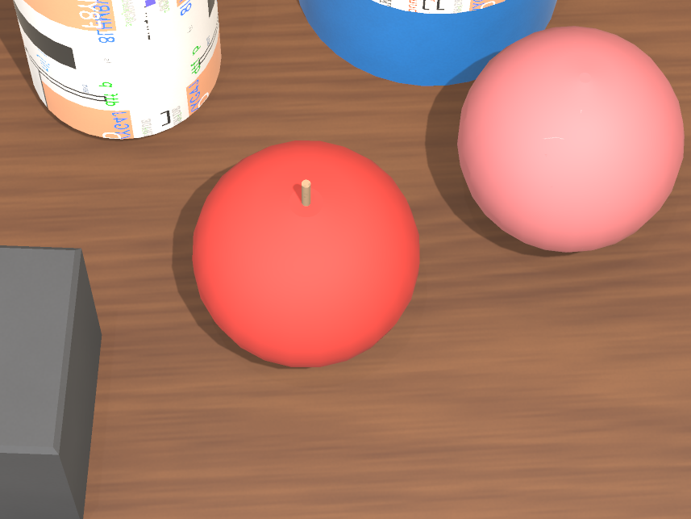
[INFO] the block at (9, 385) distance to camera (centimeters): 48.2
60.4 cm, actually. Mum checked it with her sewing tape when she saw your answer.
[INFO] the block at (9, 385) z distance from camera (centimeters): 60.4
